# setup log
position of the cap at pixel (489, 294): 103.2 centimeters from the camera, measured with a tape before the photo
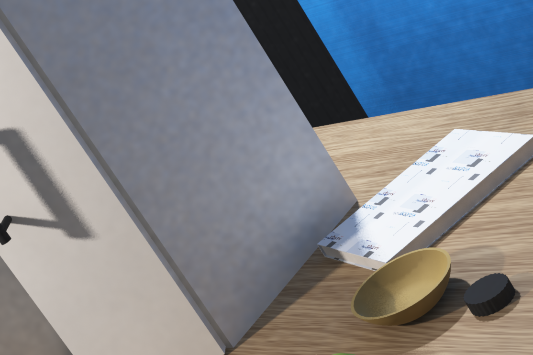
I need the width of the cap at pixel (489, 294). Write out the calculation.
Distance from the camera = 103.2 cm (your figure)
Endpoints: (468, 307), (510, 282)
Size in pixels = √((510 - 468)² + (307 - 282)²) = 49 px
Focal length ≈ 1280 px
Real size = distance from the camera × size in pixels / focal length = 103.2 × 49 / 1280 = 4.0 cm
